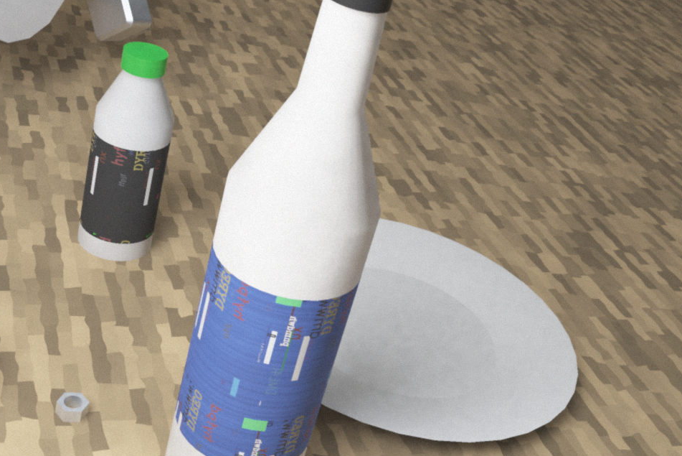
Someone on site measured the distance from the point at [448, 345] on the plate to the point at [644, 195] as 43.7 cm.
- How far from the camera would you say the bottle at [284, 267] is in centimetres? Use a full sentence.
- The camera is separated from the bottle at [284, 267] by 45.6 cm.
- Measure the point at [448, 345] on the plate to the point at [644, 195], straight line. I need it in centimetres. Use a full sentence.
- From the point at [448, 345] on the plate to the point at [644, 195] it is 43.7 cm.
